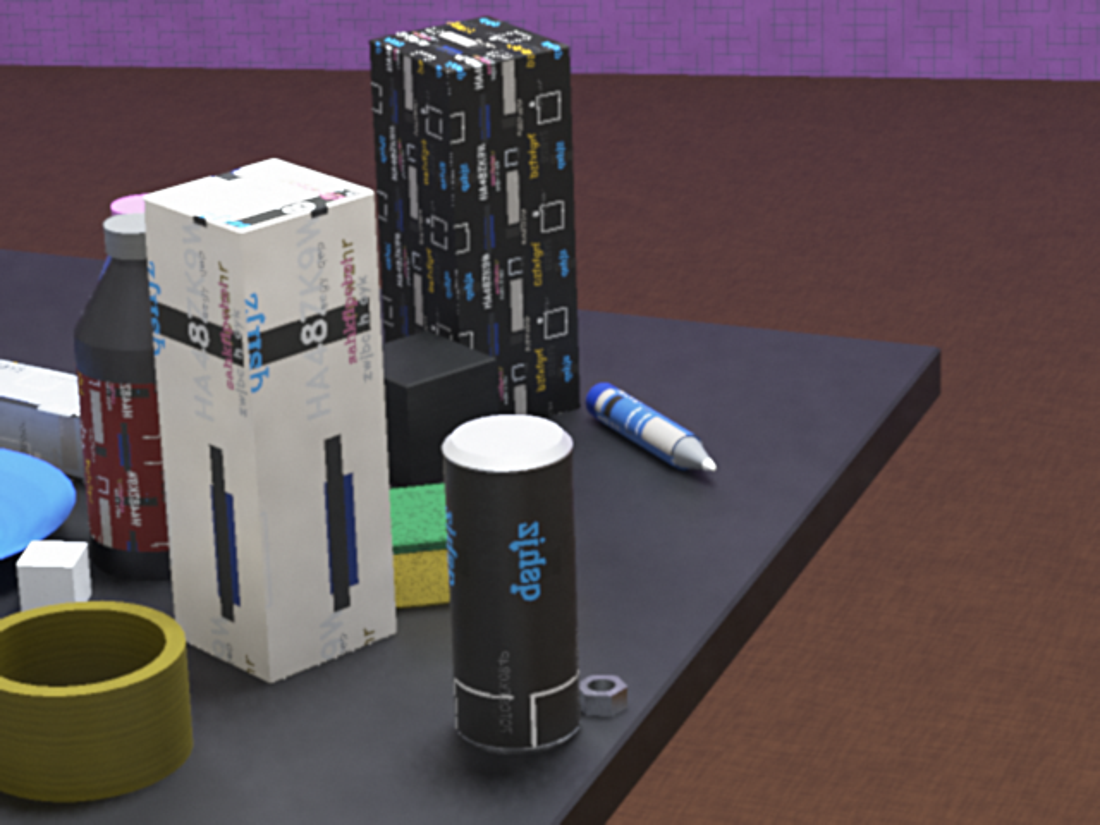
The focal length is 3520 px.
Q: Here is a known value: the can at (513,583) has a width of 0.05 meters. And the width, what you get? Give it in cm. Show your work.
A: Physical size = 5.0 cm (given)
There's nothing to calculate: the width is 5.0 cm.
